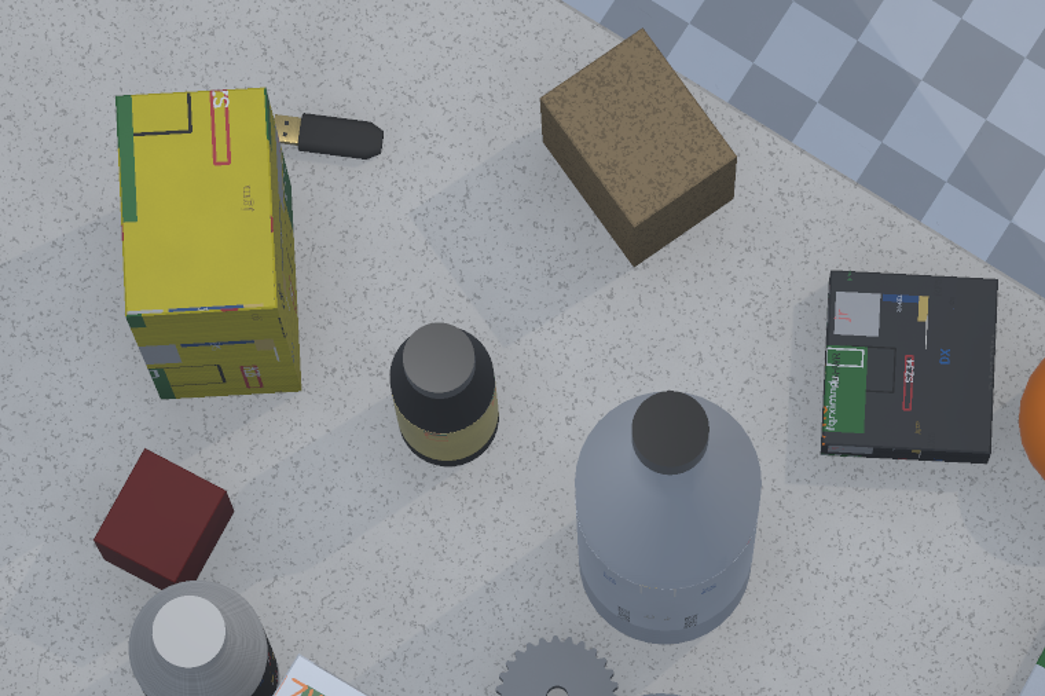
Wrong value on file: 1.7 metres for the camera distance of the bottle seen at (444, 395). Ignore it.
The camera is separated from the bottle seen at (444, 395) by 2.3 metres.
